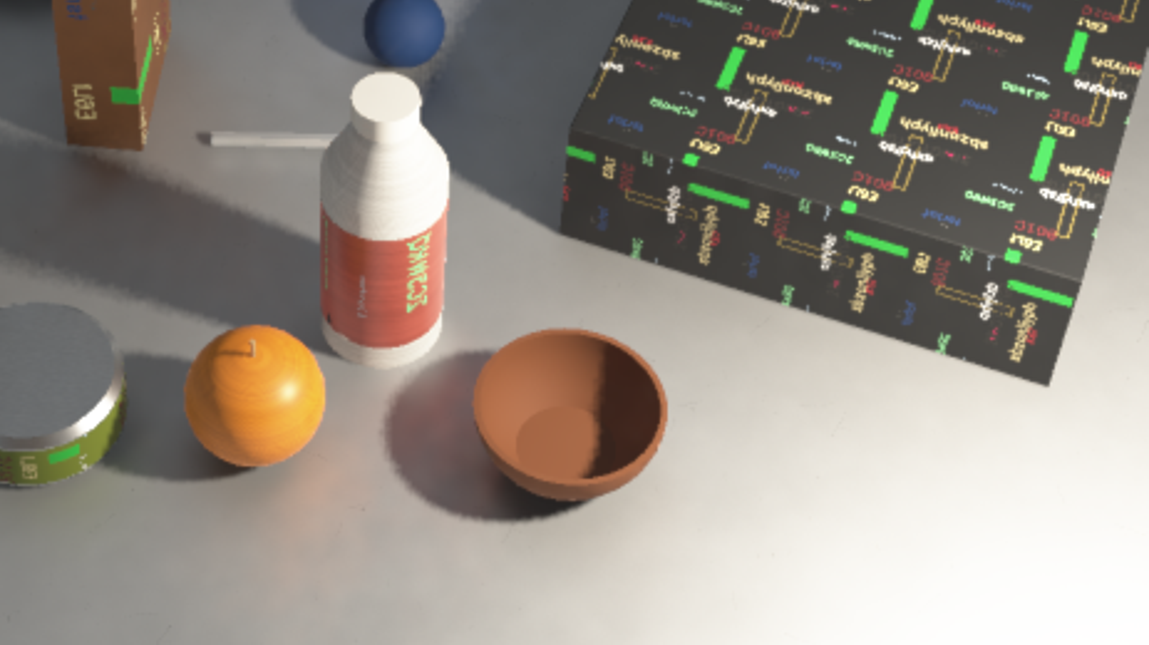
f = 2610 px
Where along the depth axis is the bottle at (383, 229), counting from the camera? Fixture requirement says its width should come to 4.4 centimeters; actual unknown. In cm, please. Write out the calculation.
Real size: about 5.6 cm
Edges: (321, 219), (445, 219)
Apparent size = 445 - 321 = 124 px
Depth = focal length * real size / apparent size = 2610 * 5.6 / 124 = 117.9 cm
